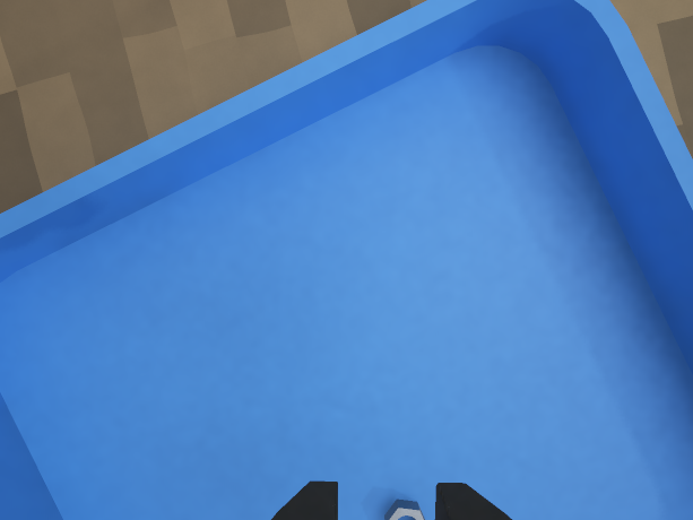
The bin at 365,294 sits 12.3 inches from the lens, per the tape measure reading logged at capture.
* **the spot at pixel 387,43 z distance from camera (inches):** 9.6
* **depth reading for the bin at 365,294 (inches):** 12.3
